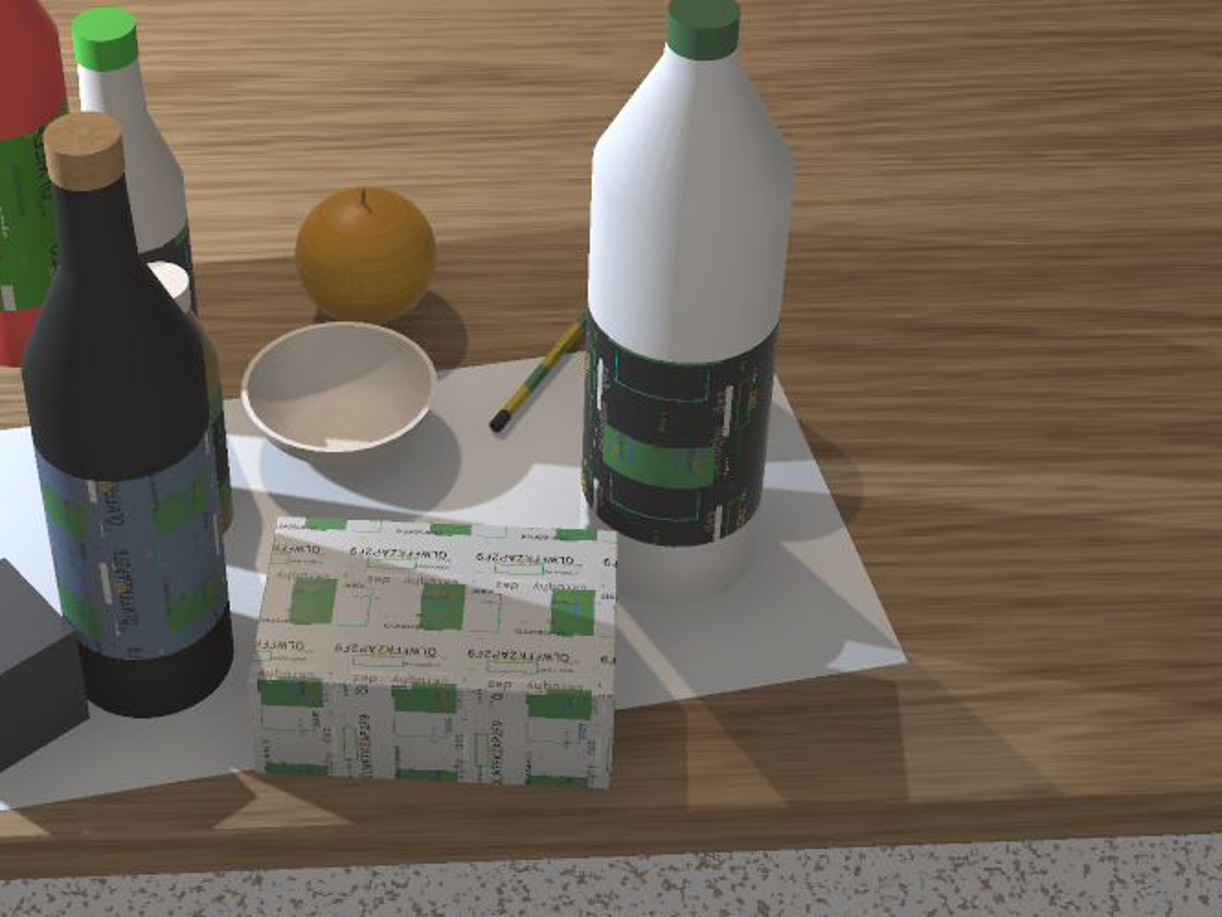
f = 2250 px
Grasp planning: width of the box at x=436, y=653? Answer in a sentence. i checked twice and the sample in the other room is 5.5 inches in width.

The physical width of the box at x=436, y=653 comes out to 6.2 inches.

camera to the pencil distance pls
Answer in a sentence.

Along the camera's viewing axis, the pencil is 47.6 inches out.

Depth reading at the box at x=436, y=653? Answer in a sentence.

The box at x=436, y=653 has a depth from the camera of 38.6 inches.

